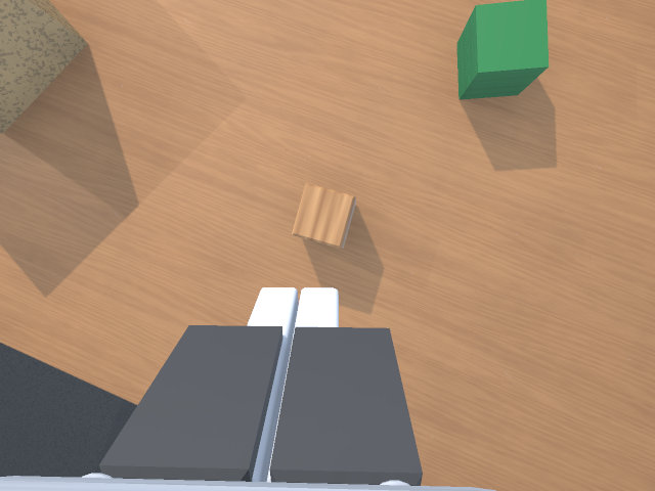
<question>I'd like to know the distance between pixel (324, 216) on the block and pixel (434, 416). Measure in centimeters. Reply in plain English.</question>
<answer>A straight line from pixel (324, 216) on the block to pixel (434, 416) would be 15.8 centimetres long.</answer>
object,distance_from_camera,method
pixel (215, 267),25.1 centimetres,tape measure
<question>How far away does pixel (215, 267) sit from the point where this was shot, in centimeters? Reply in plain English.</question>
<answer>In camera coordinates, pixel (215, 267) has a depth of 25.1 centimetres.</answer>
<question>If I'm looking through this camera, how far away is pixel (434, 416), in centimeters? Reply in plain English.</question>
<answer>Seen from the camera, pixel (434, 416) lies at a depth of 23.8 centimetres.</answer>
